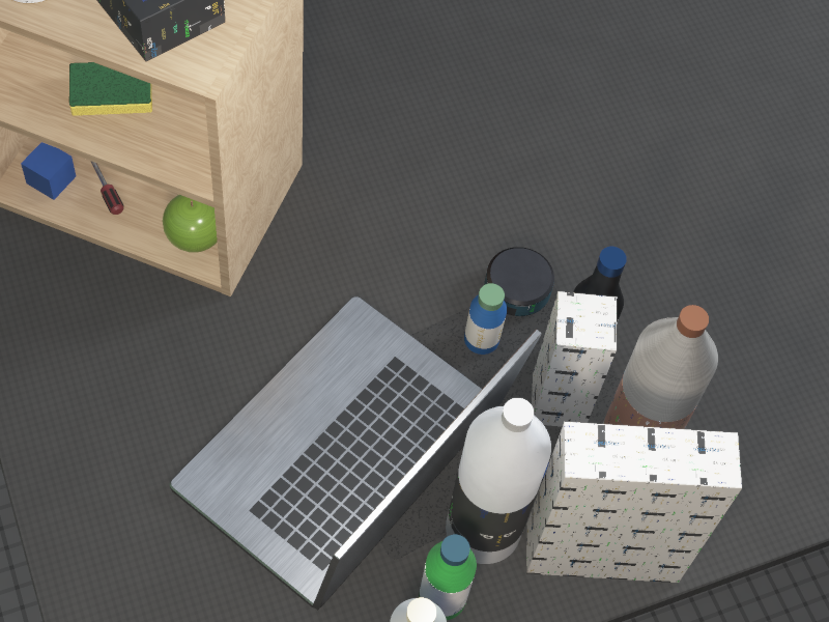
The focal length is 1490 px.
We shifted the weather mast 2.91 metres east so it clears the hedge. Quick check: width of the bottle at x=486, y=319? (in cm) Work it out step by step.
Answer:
Depth ≈ 176.7 cm
Endpoints: (468, 315), (503, 322)
Apparent size = sqrt((503 - 468)^2 + (322 - 315)^2) = 36 px
Real size = depth * apparent size / focal length = 176.7 * 36 / 1490 = 4.3 cm
